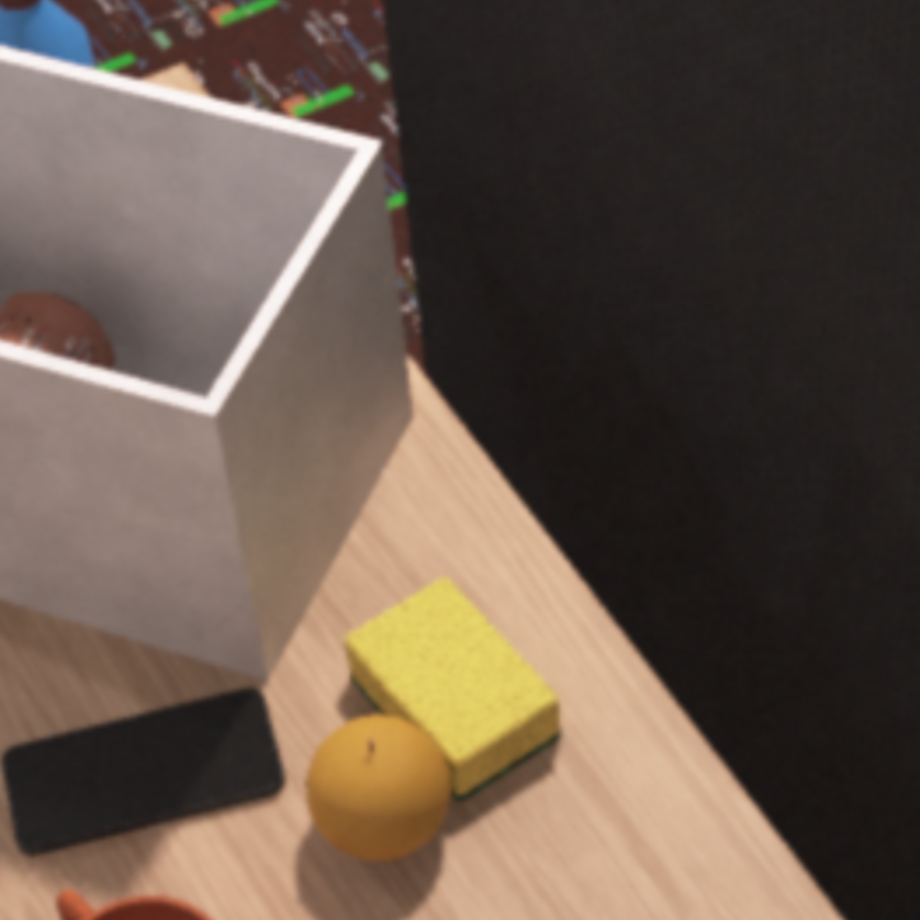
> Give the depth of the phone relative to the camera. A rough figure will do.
151 cm.
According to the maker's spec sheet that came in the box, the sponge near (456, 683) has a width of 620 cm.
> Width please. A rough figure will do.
620 cm can't be right. It looks like about 7 cm.
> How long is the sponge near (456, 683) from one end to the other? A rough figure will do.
11 cm.
